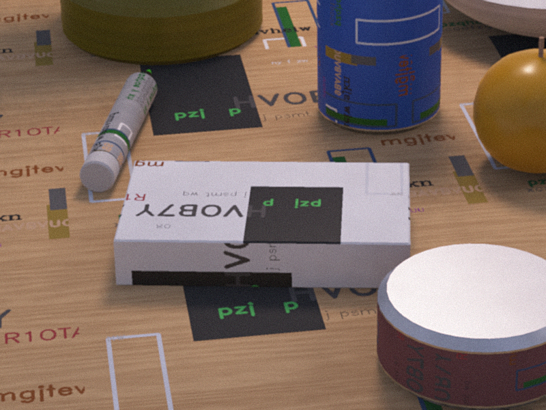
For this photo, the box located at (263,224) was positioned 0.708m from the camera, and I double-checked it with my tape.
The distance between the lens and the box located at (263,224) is 0.708m.
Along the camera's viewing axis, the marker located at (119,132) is 0.792m out.
